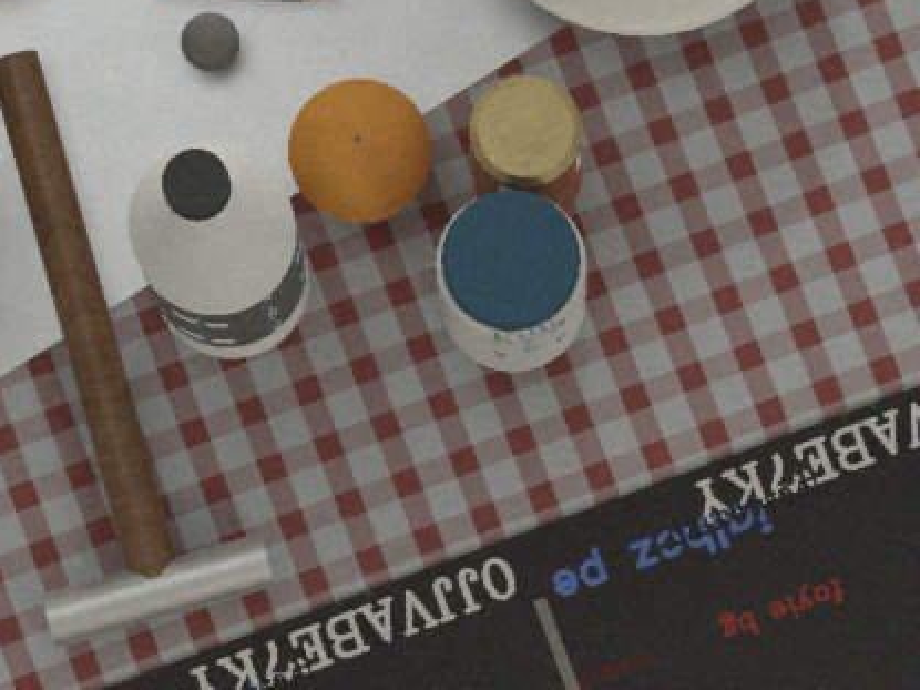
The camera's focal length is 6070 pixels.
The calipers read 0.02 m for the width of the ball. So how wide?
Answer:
0.02 m
